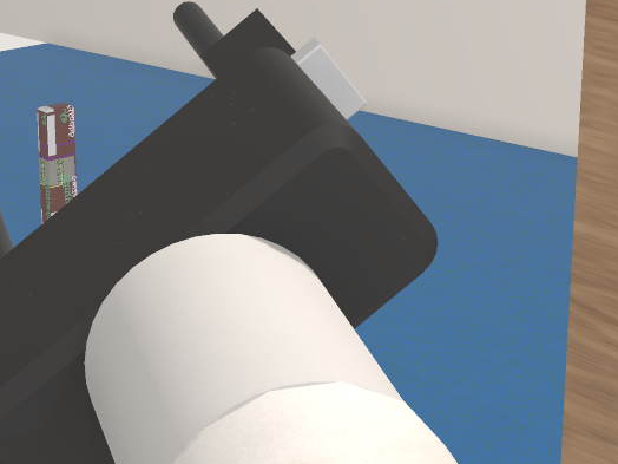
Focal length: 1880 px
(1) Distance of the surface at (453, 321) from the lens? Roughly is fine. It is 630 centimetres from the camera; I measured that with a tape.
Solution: 630 centimetres.
